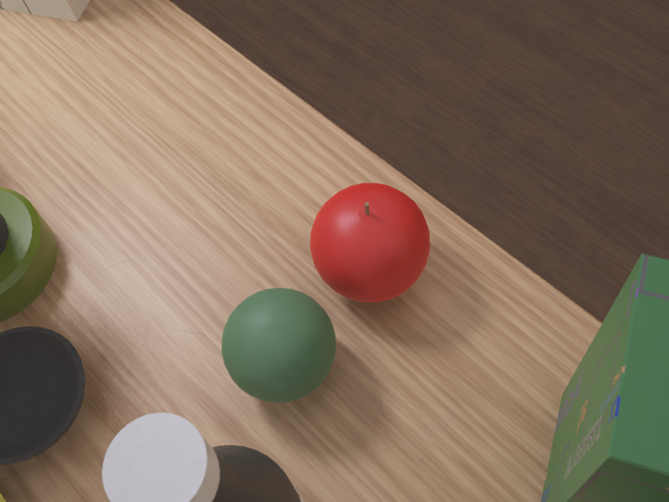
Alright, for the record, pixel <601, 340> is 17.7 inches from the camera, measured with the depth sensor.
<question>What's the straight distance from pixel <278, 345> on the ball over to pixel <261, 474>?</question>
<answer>6.8 inches</answer>
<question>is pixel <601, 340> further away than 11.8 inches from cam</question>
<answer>yes</answer>
